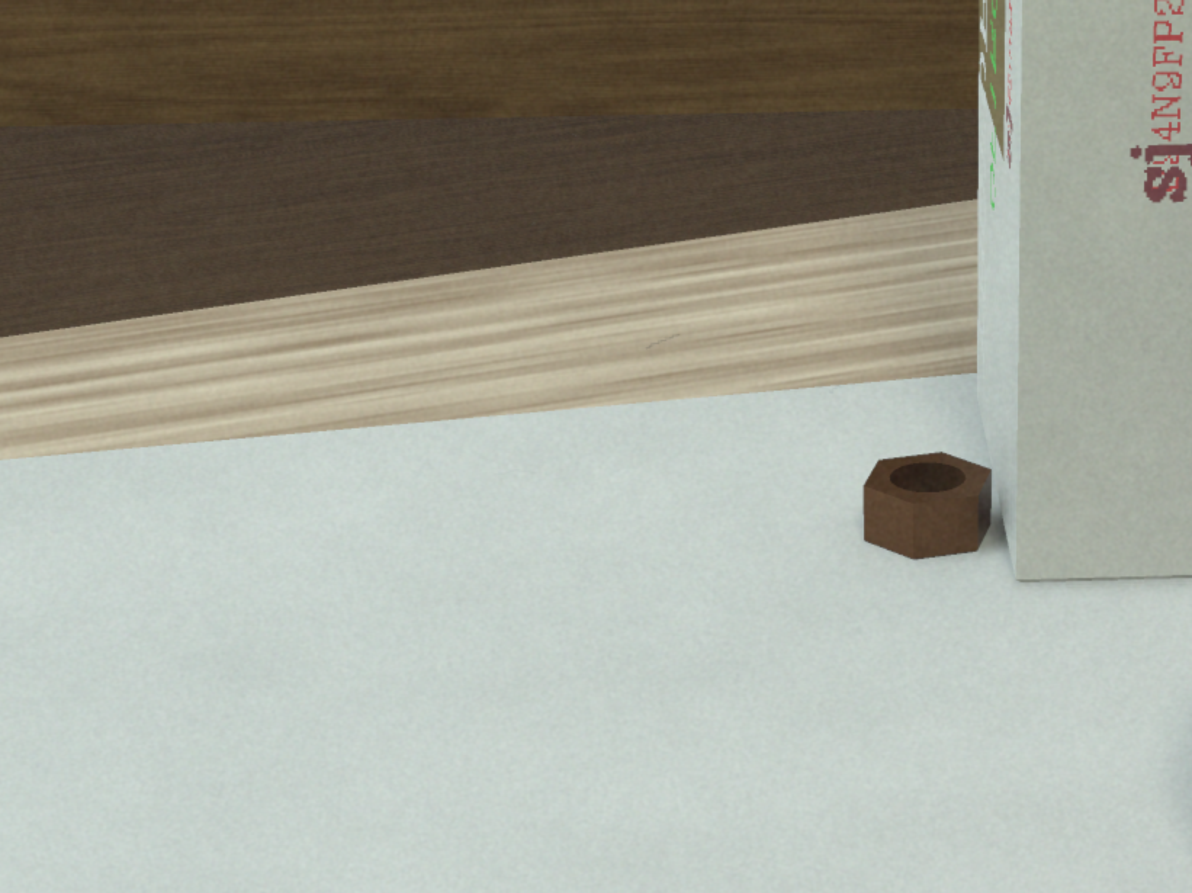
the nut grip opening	0.017 metres.
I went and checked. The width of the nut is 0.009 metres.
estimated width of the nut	0.009 metres.
